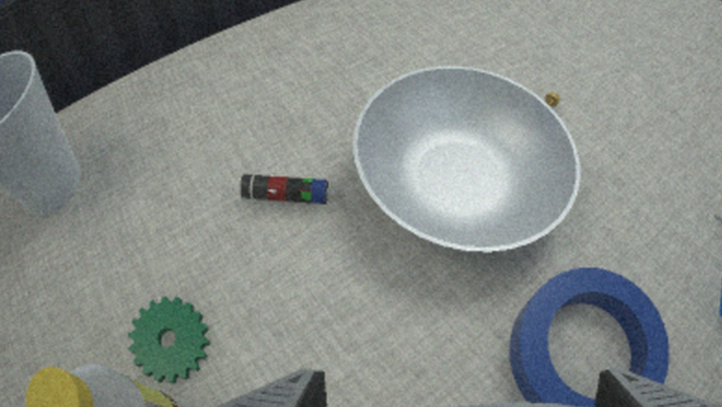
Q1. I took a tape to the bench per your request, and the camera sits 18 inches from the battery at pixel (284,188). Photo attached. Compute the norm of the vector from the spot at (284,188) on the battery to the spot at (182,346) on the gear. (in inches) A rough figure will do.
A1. Around 7 inches.

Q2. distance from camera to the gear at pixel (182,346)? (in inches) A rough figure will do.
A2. Around 15 inches.

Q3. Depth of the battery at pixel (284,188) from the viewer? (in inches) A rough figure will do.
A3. 18 inches.

